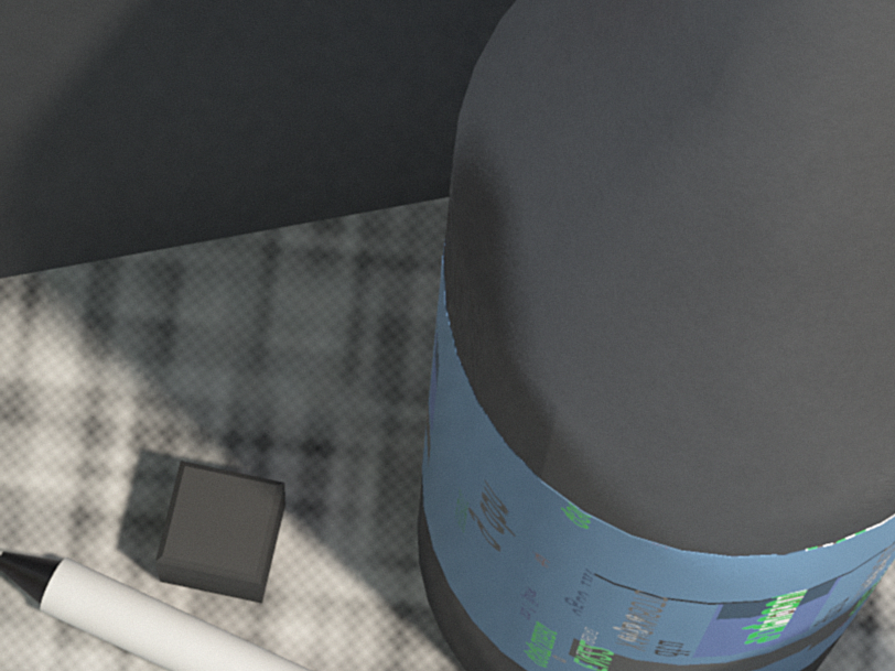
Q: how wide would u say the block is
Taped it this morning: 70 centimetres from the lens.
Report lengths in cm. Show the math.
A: Depth ≈ 70.0 cm (given)
Opposite edges: (165, 520), (276, 543)
Span in pixels = √((276 - 165)² + (543 - 520)²) = 113 px
Focal length ≈ 3510 px
Physical span = depth × span in pixels / focal length = 70.0 × 113 / 3510 = 2.3 cm
